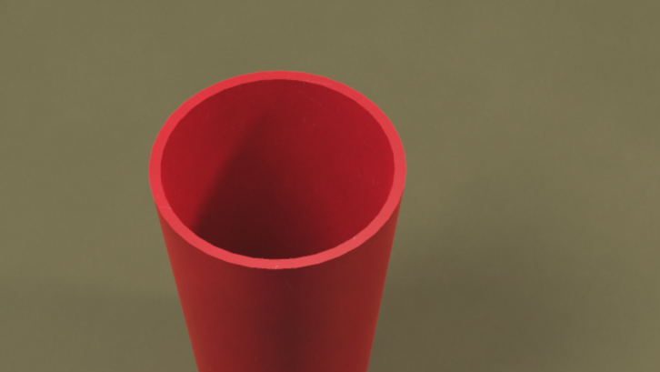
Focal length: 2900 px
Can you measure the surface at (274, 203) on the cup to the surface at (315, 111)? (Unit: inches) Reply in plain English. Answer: Roughly 1.5 in.
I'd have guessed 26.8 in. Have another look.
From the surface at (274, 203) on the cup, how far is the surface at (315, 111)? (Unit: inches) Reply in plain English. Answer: Somewhere around 1.5 in.
